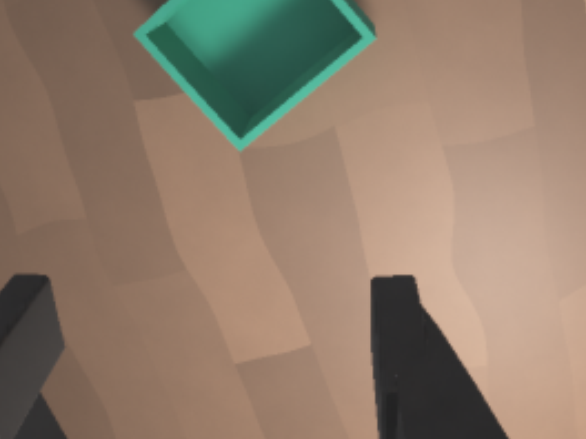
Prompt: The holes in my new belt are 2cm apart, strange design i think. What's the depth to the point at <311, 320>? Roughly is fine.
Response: 46cm

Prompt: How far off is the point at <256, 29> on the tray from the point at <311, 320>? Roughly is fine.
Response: 19cm

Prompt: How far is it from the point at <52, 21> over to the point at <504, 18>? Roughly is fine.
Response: 26cm

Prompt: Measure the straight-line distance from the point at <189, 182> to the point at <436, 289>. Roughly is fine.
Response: 17cm

